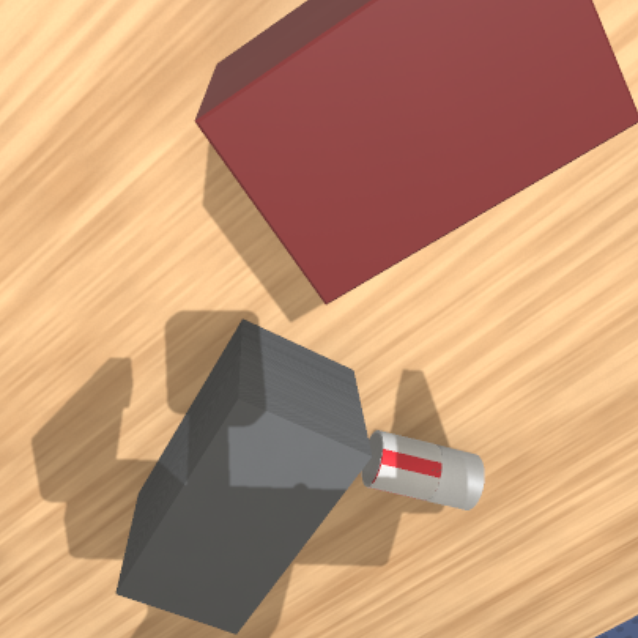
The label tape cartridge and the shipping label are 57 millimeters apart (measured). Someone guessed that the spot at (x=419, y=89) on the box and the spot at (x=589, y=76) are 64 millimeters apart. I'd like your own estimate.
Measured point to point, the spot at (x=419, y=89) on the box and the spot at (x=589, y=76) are 41 millimeters apart.
